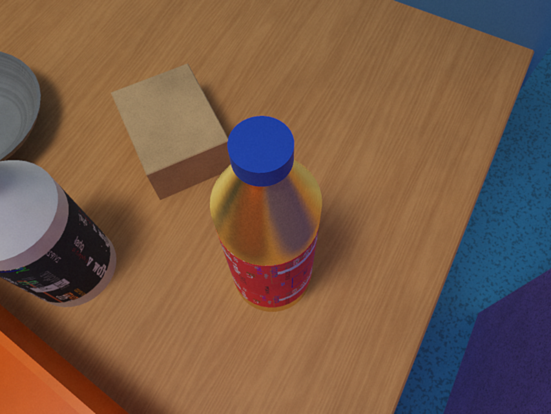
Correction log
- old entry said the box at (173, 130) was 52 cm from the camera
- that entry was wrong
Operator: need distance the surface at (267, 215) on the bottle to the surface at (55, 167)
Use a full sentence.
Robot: Taking depth into account, the surface at (267, 215) on the bottle and the surface at (55, 167) are 28 cm apart.
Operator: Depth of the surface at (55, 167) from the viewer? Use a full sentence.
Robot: Measured from the camera, the surface at (55, 167) is 44 cm away.
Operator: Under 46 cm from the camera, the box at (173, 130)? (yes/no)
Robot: Yes.
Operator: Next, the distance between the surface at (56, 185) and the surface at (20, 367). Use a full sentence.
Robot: The direct distance between the surface at (56, 185) and the surface at (20, 367) works out to 15 cm.
